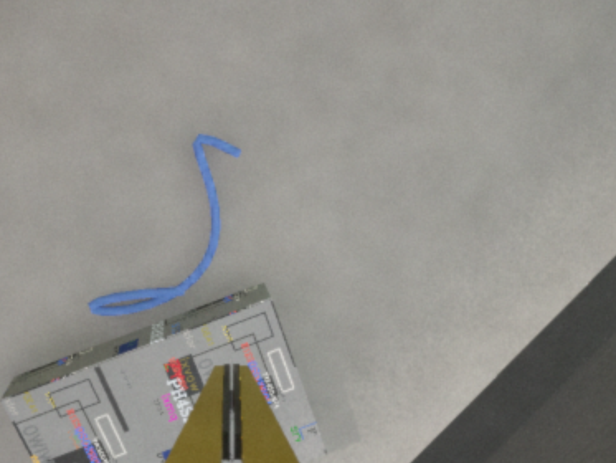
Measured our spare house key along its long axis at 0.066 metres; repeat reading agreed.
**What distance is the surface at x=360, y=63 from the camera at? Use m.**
0.363

